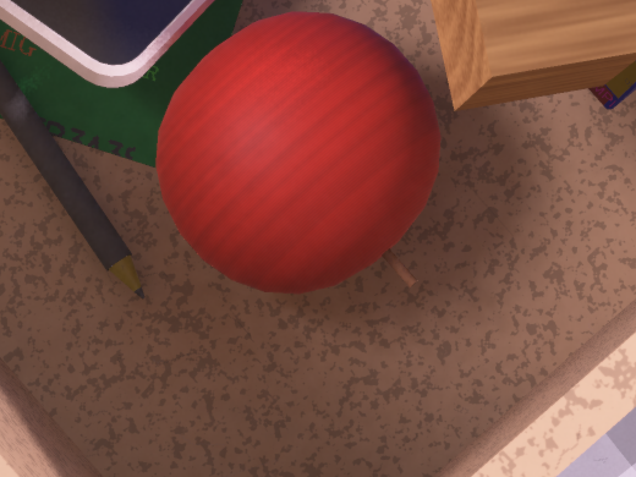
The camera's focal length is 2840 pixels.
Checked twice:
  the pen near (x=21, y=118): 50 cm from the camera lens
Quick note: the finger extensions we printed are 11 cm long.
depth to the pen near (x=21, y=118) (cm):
50
